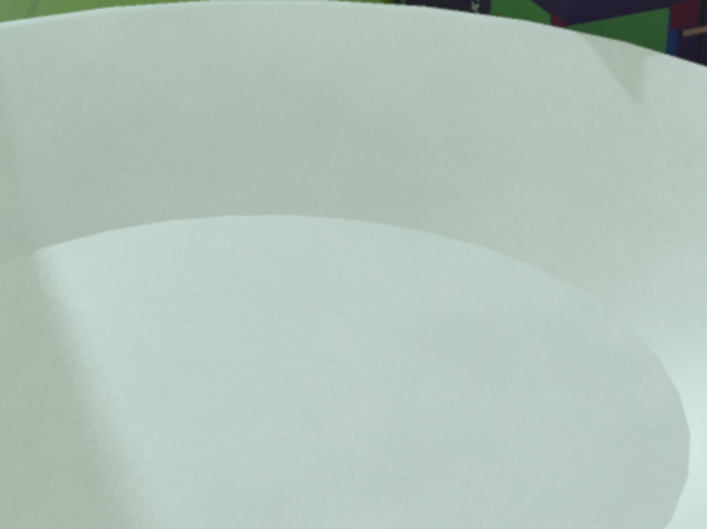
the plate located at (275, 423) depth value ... 28.4 cm
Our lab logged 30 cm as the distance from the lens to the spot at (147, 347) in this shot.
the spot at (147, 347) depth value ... 30 cm
